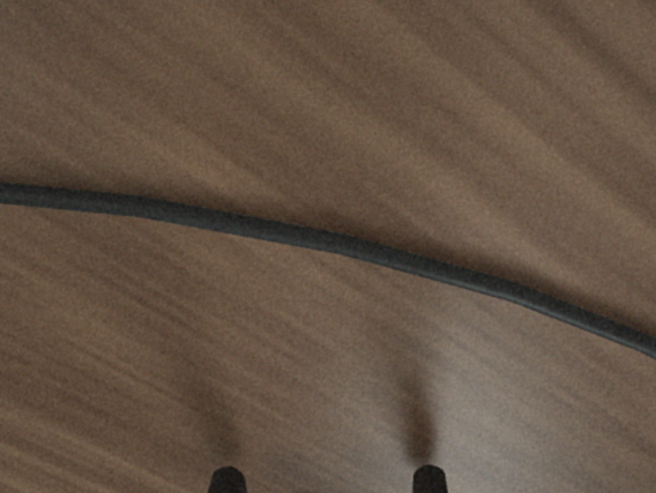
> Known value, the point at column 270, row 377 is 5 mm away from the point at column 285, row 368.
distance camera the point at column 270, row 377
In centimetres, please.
Roughly 13.2 centimetres
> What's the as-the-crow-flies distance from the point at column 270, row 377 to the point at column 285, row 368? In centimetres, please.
0.5 centimetres
